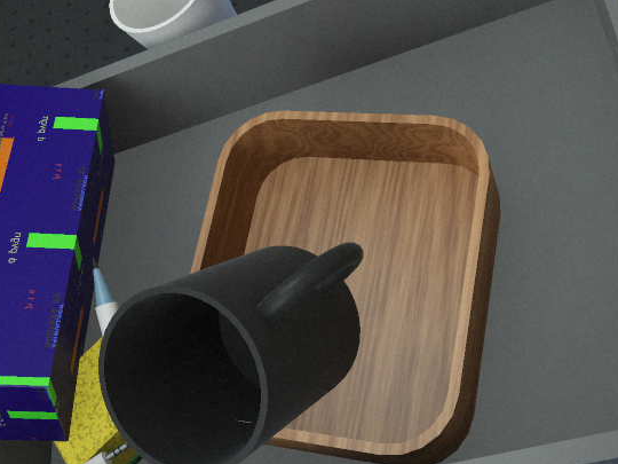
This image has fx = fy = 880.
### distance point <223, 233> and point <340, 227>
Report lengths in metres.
0.065 m

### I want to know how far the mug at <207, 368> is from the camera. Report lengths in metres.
0.445 m

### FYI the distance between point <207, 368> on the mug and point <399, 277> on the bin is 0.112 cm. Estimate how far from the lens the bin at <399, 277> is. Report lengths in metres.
0.472 m

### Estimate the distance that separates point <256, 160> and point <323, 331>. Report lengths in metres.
0.141 m

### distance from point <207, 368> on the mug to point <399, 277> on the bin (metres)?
Roughly 0.112 m. The 0.112 cm figure must have the wrong number or unit.

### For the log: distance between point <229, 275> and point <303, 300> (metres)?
0.037 m

